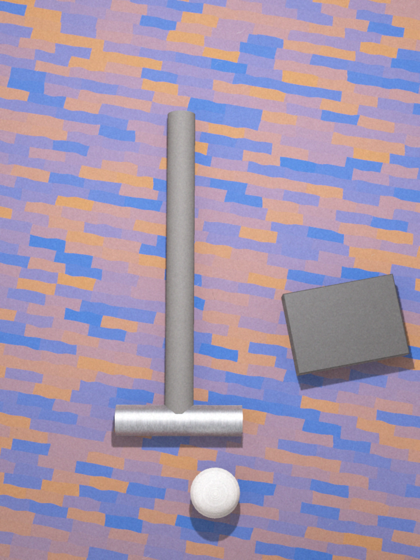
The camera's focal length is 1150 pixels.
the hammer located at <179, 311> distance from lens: 1.007 m
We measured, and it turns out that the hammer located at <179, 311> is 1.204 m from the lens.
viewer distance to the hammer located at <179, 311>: 1.204 m
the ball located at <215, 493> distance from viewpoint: 1.157 m
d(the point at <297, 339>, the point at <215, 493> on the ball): 0.179 m
